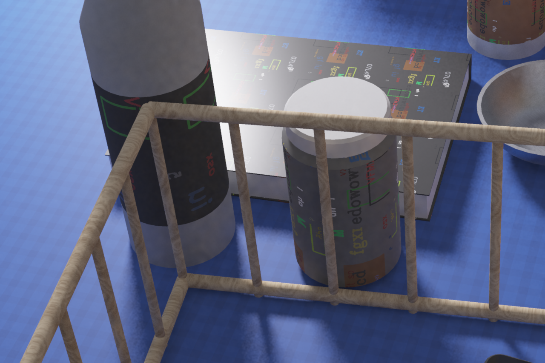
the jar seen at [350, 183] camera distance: 32 inches.
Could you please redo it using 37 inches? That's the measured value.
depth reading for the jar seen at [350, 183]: 37 inches.
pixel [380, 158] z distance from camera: 37 inches.
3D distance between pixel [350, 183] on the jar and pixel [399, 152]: 6 inches.
